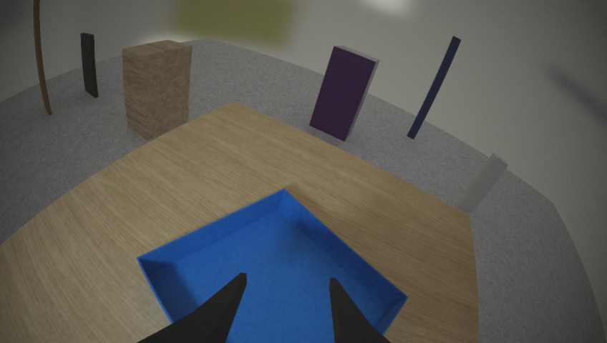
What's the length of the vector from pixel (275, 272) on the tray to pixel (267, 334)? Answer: 8.5 cm.
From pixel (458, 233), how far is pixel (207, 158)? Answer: 55 cm.
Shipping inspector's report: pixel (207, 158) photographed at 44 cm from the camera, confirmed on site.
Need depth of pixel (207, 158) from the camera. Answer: 44 cm.
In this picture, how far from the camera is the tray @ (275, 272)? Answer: 30 cm.
